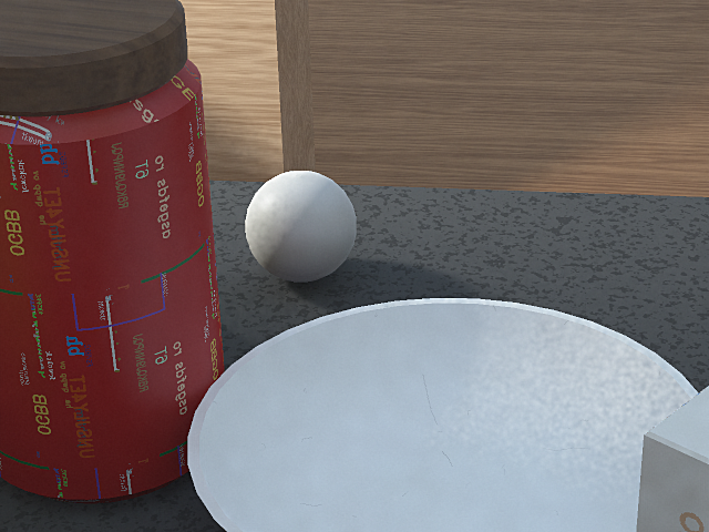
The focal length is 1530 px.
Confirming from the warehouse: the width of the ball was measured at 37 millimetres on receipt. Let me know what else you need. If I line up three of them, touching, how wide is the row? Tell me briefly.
Going by the figure you gave, it's 111 millimetres.
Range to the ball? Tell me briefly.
It's 502 millimetres away.
